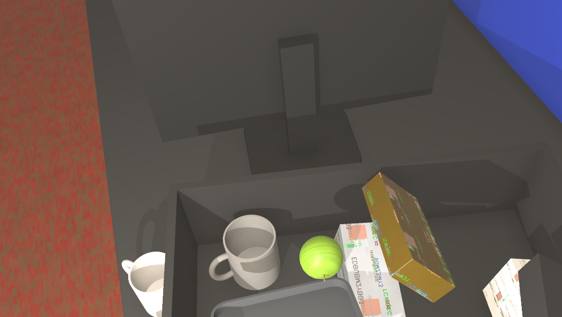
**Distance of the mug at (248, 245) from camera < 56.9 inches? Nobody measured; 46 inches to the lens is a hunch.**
yes

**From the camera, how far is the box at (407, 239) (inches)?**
28.4

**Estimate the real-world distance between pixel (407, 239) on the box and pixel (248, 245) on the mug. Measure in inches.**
12.9

